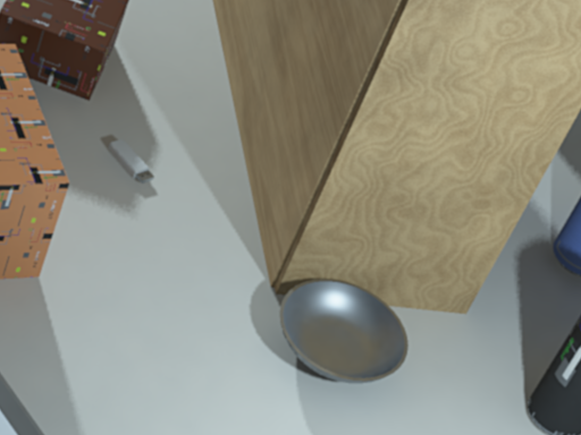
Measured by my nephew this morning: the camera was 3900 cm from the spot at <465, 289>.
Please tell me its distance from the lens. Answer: Roughly 158 cm. The 3900 cm figure must have the wrong number or unit.
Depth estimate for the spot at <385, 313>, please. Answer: ~154 cm
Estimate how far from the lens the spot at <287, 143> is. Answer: ~155 cm
